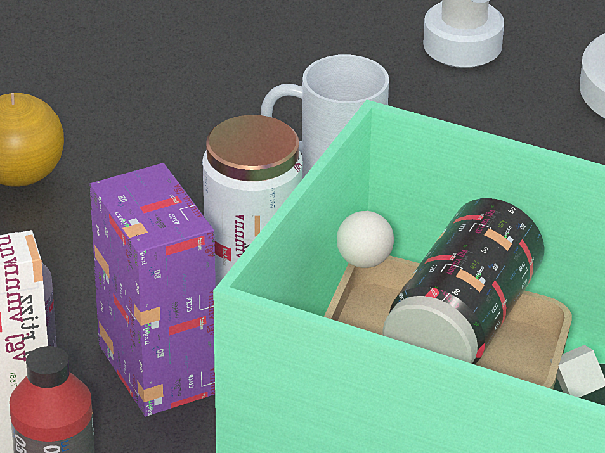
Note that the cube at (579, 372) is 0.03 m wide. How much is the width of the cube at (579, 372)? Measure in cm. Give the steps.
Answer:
Actual size: about 3.0 cm (as stated)
So the width is 3.0 cm.
